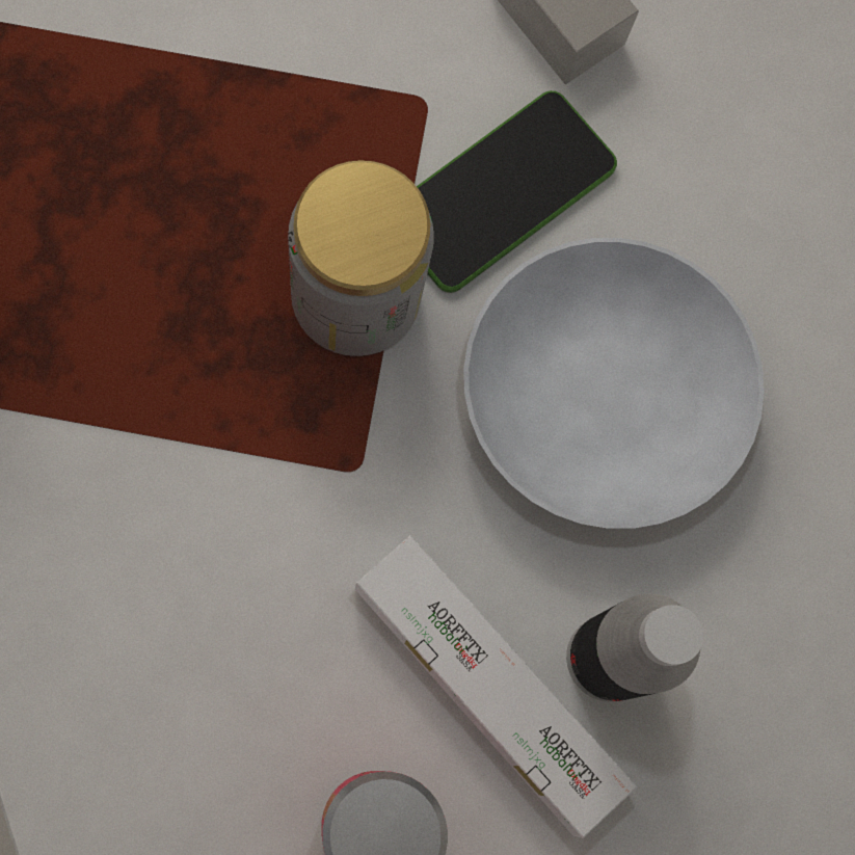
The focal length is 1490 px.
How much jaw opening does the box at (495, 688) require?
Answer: ~4.6 centimeters.
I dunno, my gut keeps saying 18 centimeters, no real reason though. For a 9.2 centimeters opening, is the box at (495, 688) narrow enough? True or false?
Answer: True.
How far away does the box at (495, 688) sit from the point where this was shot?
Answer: ~88 centimeters.
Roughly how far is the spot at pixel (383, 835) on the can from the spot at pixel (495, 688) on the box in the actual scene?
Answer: ~13.7 centimeters.
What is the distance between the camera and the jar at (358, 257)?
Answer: ~83.4 centimeters.
